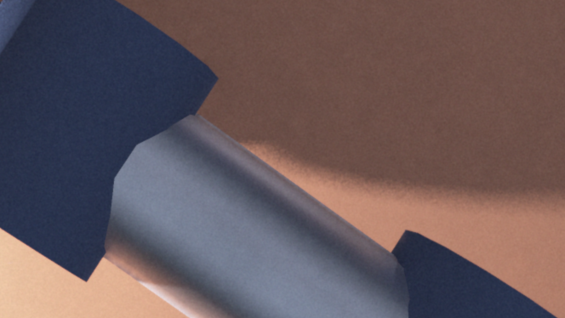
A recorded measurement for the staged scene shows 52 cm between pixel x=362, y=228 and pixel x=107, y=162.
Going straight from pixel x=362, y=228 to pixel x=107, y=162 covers 52 cm.
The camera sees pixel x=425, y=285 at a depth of 89 cm.
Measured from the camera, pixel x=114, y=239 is 87 cm away.
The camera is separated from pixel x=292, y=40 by 137 cm.
